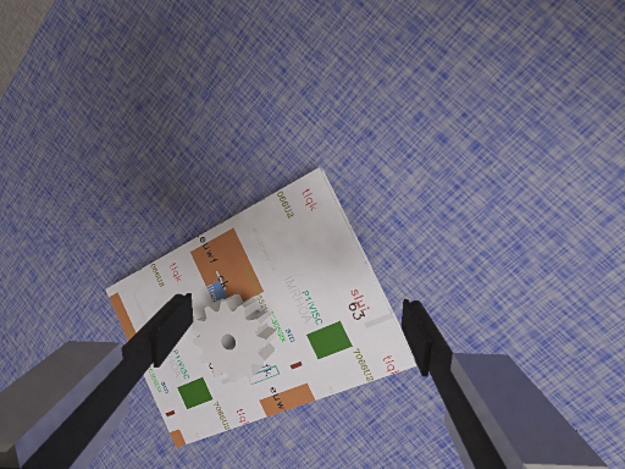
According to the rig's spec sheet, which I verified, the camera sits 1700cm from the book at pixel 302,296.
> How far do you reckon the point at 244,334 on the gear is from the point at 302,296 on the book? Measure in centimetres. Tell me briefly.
Around 4.5cm.
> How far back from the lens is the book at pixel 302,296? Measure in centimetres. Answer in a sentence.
That 1700cm doesn't fit this picture. I'd estimate 23.4cm.
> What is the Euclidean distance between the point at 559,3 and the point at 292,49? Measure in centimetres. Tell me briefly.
About 15.4cm, straight-line.
